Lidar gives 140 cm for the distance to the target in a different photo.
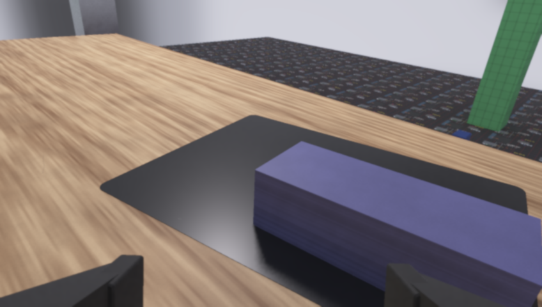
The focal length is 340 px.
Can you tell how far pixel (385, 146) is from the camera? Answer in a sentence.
The camera sees pixel (385, 146) at a depth of 35 cm.
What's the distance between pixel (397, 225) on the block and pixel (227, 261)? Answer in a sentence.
Measured in 3D, the distance from pixel (397, 225) on the block to pixel (227, 261) is 9 cm.
